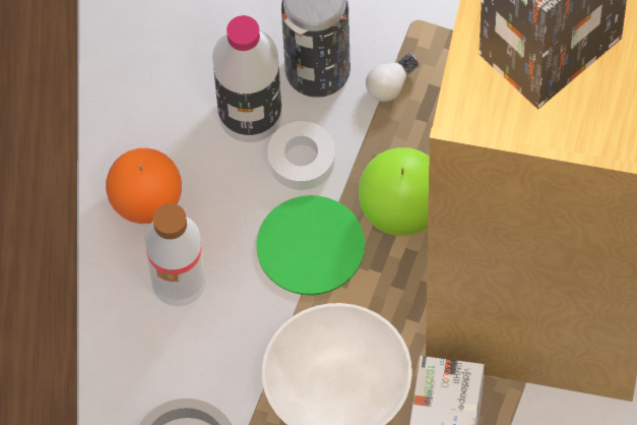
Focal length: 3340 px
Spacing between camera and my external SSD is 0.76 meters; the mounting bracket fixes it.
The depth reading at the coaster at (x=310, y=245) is 3.13 meters.
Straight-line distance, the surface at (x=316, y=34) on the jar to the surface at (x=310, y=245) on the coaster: 0.2 meters.
